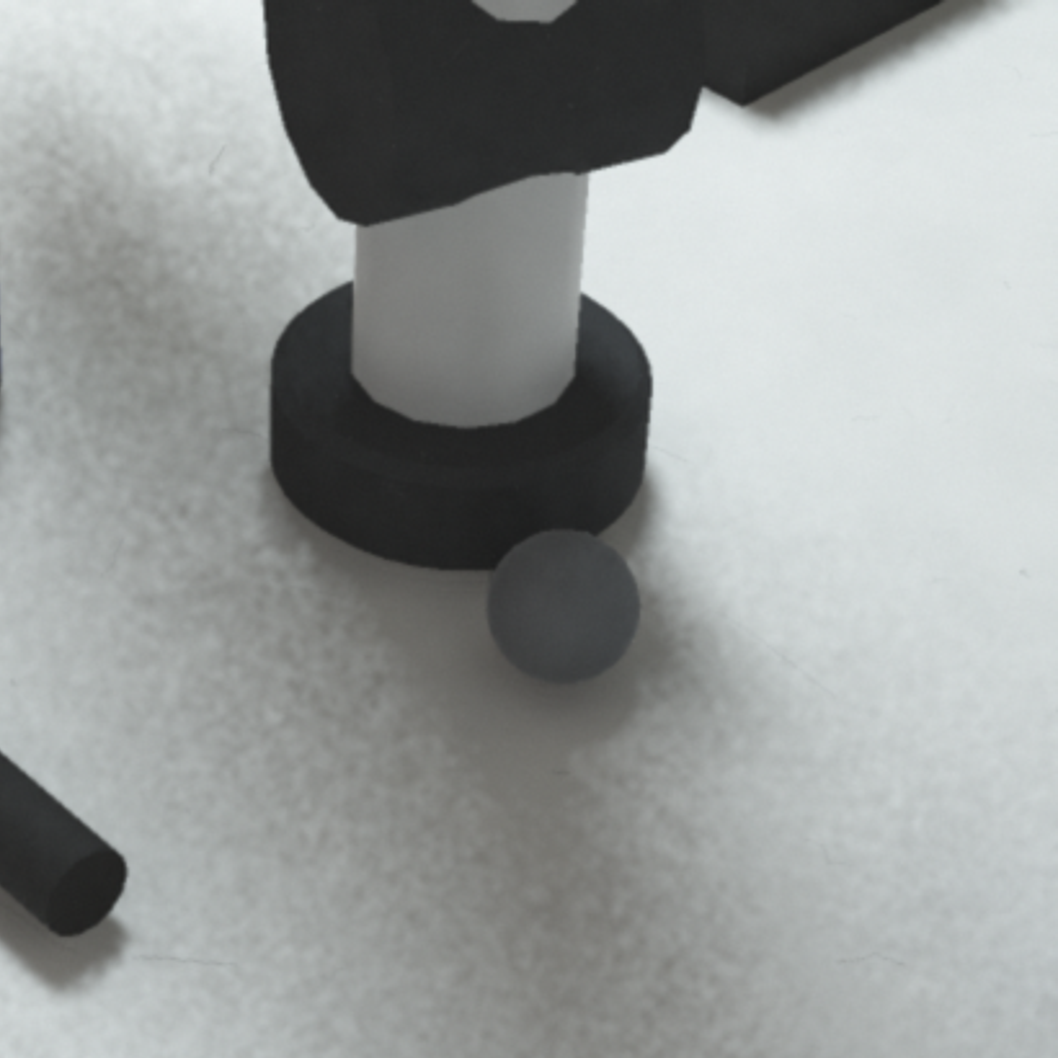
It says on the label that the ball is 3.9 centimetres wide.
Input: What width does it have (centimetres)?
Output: 3.9
